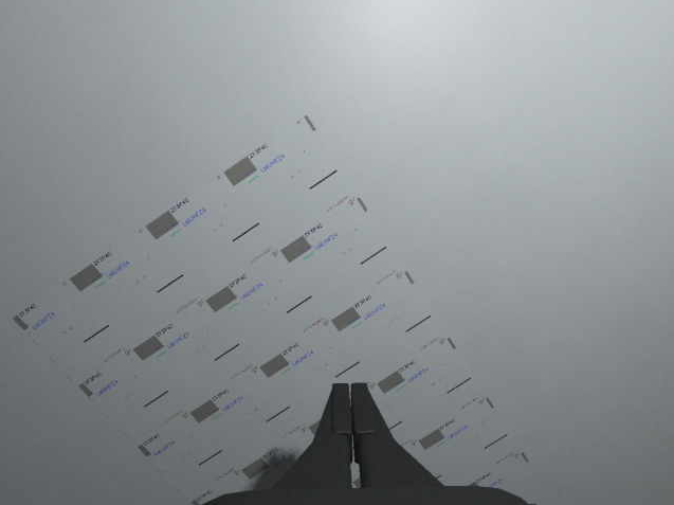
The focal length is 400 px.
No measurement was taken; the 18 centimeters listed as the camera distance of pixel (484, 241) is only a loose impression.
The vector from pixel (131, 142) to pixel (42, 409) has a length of 18 centimeters.
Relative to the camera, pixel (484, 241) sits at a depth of 25 centimeters.
